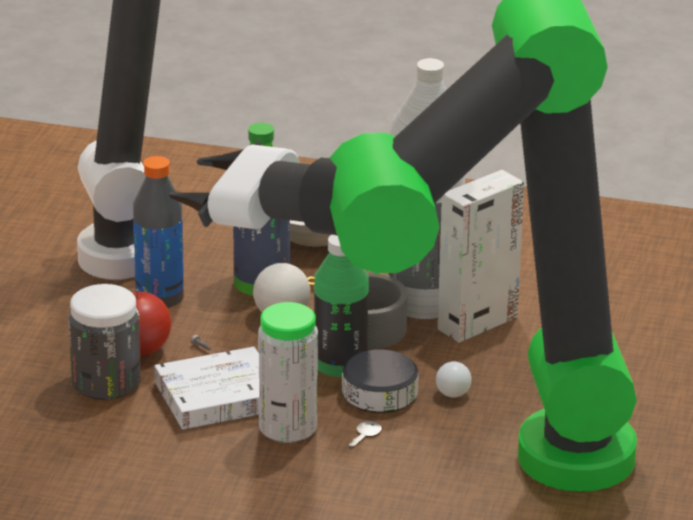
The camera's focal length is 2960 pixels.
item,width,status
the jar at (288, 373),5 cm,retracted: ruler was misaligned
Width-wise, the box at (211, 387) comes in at 11 cm.
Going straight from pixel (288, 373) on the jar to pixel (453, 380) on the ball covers 21 cm.
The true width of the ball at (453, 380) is 4 cm.
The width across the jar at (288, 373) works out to 6 cm.
